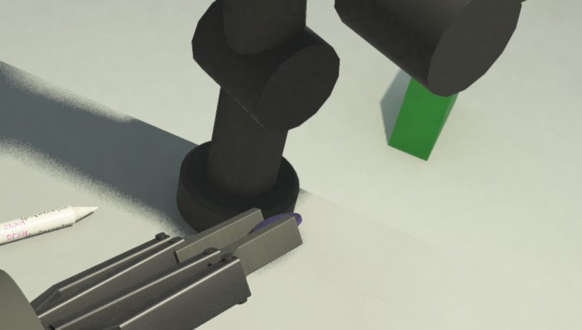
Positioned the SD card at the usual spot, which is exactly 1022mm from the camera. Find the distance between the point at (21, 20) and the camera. 2389mm
